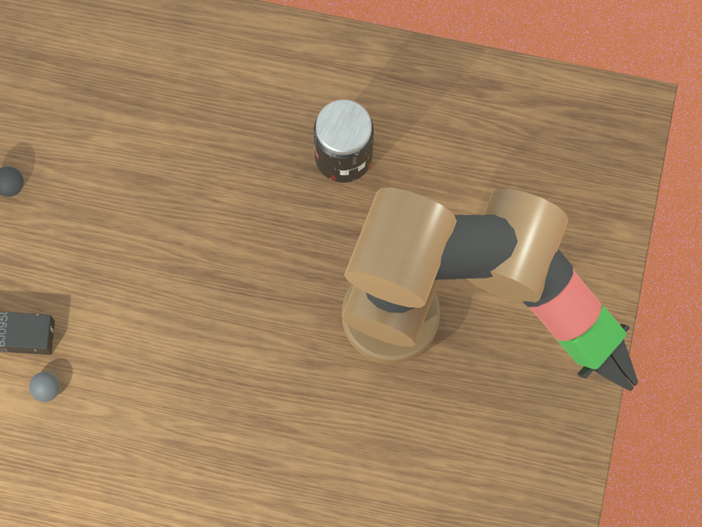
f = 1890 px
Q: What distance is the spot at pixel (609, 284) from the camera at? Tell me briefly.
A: Estimated at 2.58 m.
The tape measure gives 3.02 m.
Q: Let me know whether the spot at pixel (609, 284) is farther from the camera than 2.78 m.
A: Yes.
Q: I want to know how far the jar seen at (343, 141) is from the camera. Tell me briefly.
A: 2.92 m from the camera.
